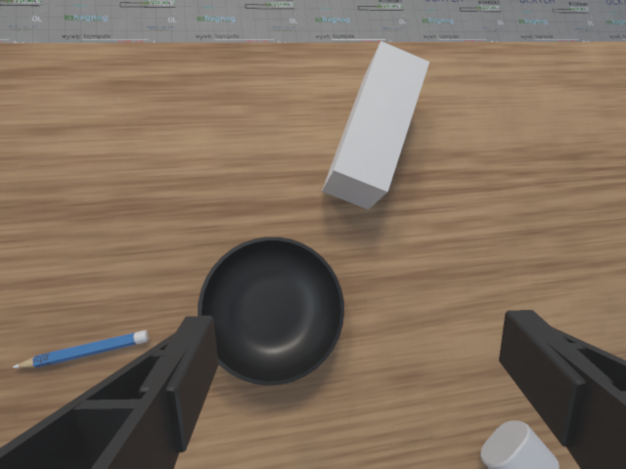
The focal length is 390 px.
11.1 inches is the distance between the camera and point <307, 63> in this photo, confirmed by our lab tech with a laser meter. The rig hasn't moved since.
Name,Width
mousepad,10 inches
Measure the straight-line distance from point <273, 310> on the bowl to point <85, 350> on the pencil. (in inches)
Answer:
Approximately 4.1 inches
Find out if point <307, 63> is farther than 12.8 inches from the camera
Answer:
No
